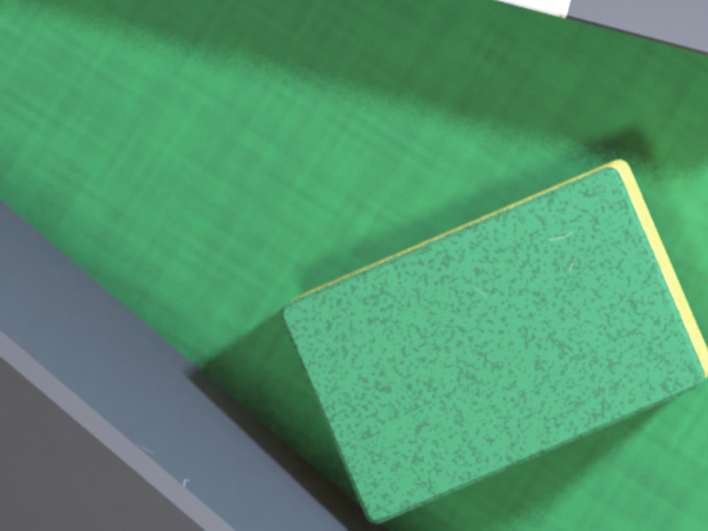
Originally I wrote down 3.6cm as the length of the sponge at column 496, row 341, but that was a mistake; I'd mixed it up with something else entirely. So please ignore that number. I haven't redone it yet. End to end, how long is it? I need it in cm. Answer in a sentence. The overall length of the sponge at column 496, row 341 works out to 8.9cm.
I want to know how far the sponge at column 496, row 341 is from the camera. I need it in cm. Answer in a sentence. The camera sees the sponge at column 496, row 341 at a depth of 99.9cm.
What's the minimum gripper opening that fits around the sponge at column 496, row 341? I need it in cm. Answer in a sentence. The sponge at column 496, row 341 has a width of 5.7cm.
